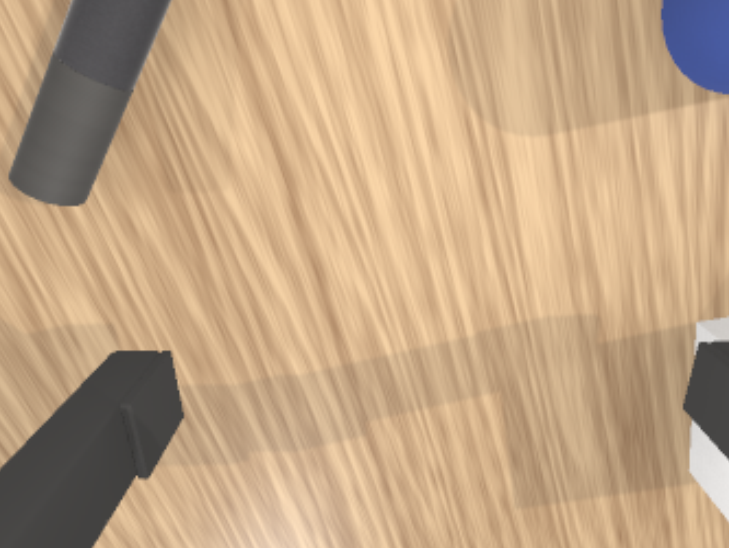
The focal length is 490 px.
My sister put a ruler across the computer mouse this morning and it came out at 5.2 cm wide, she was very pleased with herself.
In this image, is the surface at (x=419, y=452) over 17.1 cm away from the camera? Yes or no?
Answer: No
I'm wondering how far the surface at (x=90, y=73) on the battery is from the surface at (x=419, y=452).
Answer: Approximately 12 cm
